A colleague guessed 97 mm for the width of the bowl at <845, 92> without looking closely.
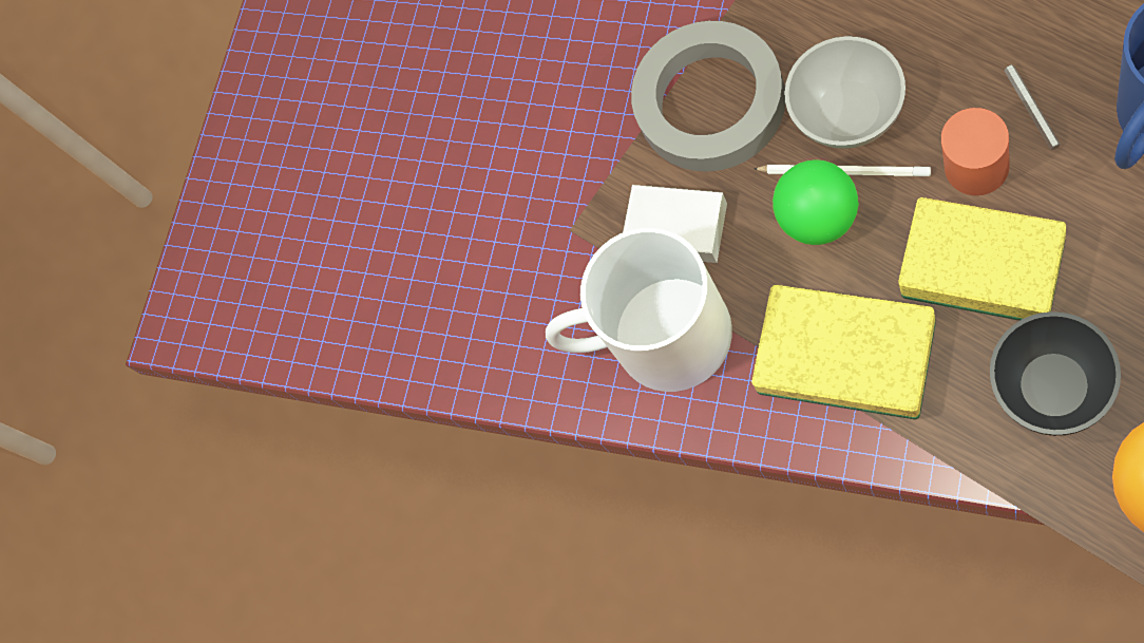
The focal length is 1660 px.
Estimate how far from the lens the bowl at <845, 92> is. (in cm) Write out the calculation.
True span ≈ 8.5 cm
Opposite edges: (804, 133), (887, 50)
Span in pixels = √((887 - 804)² + (133 - 50)²) = 117 px
Depth = focal length × true span / span in pixels = 1660 × 8.5 / 117 = 120.6 cm
